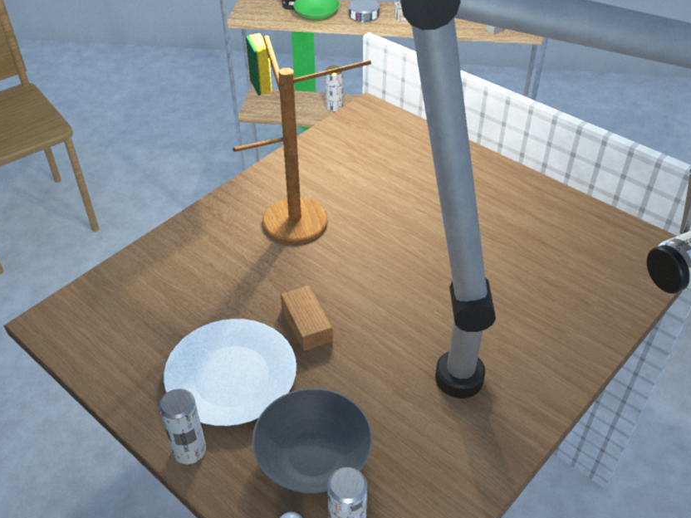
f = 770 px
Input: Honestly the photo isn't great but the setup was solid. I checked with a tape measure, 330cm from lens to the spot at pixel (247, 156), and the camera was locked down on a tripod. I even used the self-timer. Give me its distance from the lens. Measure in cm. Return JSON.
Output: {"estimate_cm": 330}
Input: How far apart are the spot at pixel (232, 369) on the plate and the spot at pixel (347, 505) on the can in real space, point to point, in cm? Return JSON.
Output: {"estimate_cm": 39.3}
